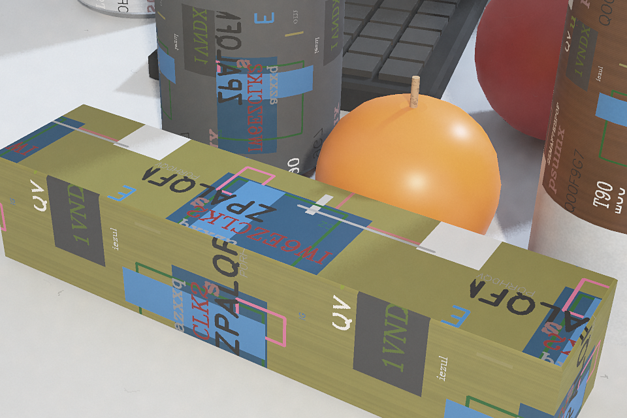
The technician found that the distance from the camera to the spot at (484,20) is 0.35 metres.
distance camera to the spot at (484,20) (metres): 0.35
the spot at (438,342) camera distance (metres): 0.224
